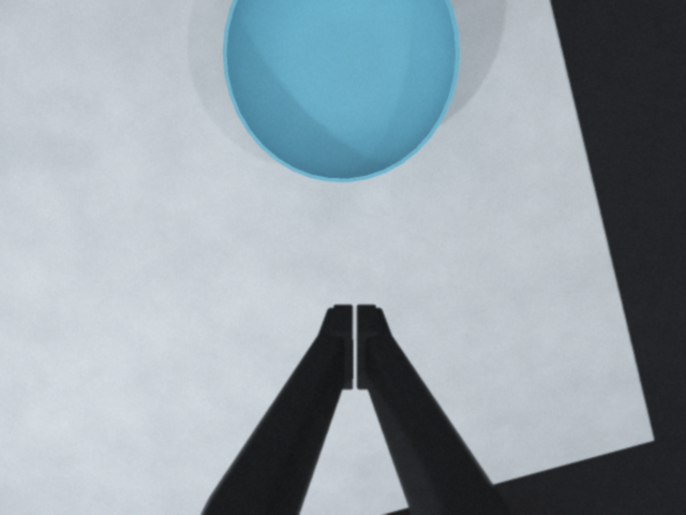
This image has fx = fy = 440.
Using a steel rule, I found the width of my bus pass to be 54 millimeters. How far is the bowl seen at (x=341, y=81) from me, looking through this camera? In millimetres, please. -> About 356 millimeters
